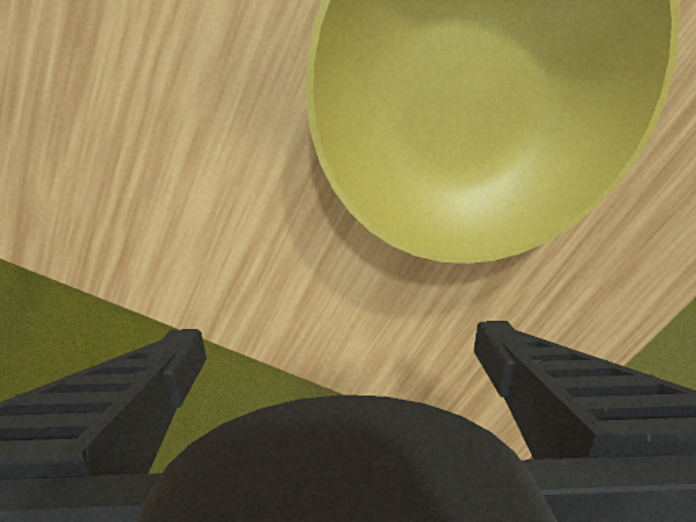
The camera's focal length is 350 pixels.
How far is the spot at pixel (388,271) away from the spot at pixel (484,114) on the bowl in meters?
roughly 0.097 m
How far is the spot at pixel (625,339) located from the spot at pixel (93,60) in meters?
roughly 0.348 m
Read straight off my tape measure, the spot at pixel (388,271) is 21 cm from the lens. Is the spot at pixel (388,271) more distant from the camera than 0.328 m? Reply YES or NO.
NO
